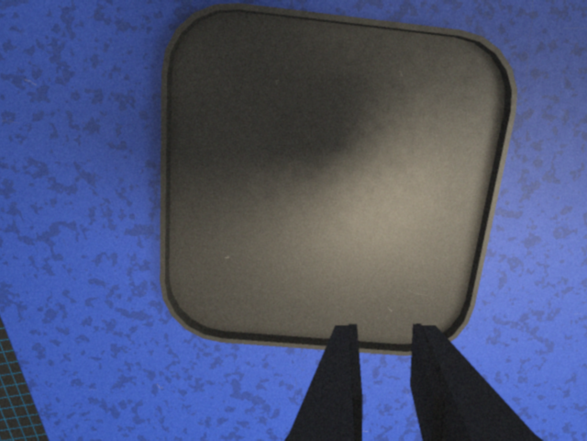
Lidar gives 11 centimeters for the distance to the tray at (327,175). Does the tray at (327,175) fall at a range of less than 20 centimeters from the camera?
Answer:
Yes
